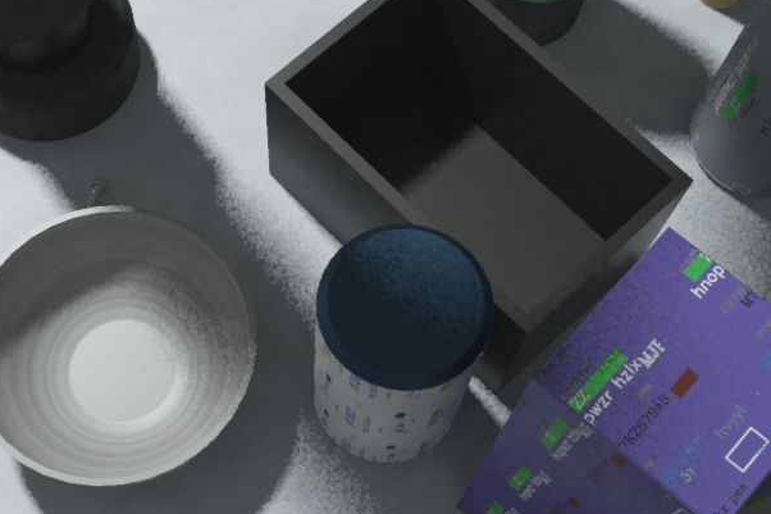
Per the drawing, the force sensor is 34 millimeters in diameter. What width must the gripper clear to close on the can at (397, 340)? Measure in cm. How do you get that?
Distance from the camera ≈ 44.7 cm
Edge pixels: (316, 341), (485, 346)
Size in pixels = √((485 - 316)² + (346 - 341)²) = 169 px
Focal length ≈ 1220 px
True size = distance from the camera × size in pixels / focal length = 44.7 × 169 / 1220 = 6.2 cm
